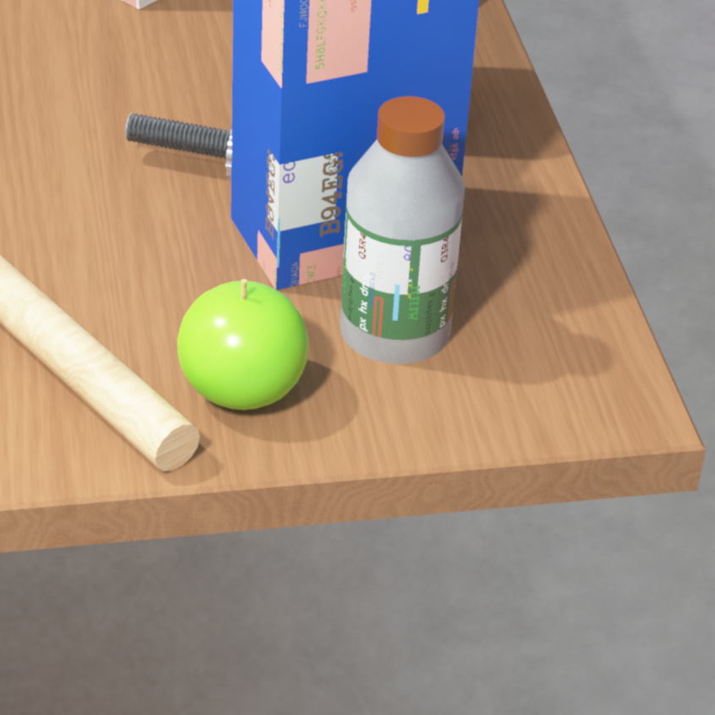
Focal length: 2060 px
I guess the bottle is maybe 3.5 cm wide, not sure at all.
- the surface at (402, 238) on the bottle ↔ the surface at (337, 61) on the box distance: 8.9 cm.
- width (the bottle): 5.4 cm.
